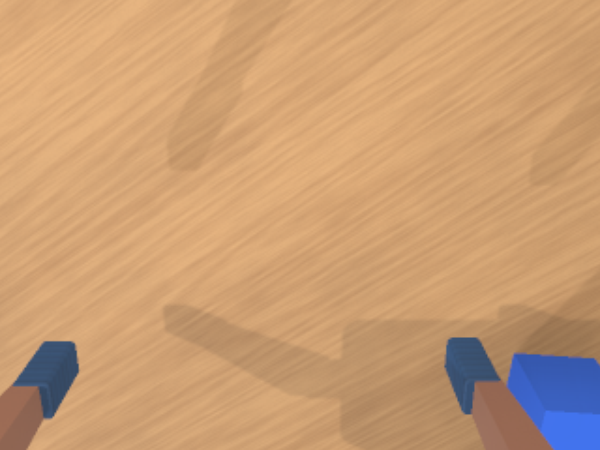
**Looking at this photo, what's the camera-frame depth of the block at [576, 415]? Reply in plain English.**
The depth is 184 mm.

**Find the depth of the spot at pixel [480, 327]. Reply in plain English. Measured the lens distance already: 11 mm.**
11 mm can't be right. It looks like about 207 mm.

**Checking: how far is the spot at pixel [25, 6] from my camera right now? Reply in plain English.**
About 167 mm.

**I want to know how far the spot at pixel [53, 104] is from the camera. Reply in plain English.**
That's 178 mm.

